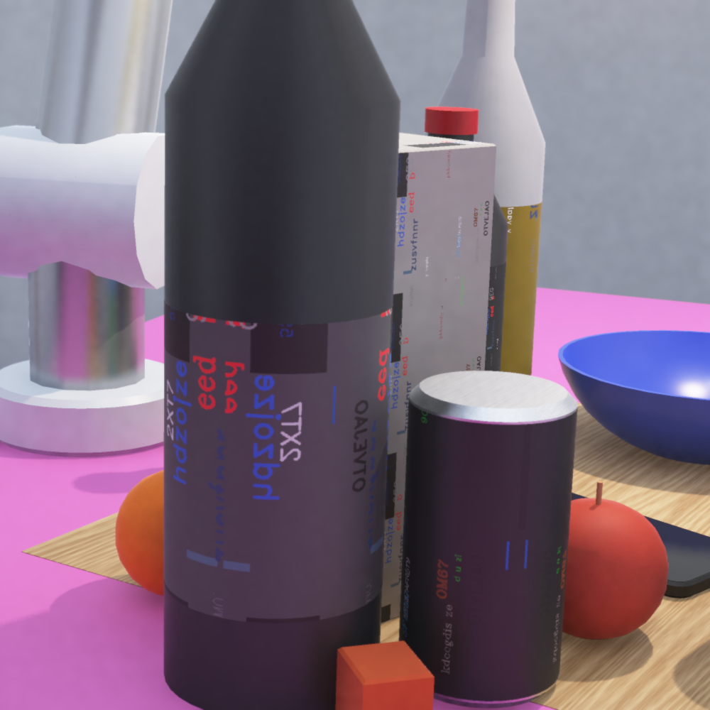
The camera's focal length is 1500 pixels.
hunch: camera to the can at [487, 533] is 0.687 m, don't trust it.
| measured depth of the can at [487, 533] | 0.569 m |
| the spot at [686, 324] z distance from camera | 1.313 m |
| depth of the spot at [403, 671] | 0.557 m |
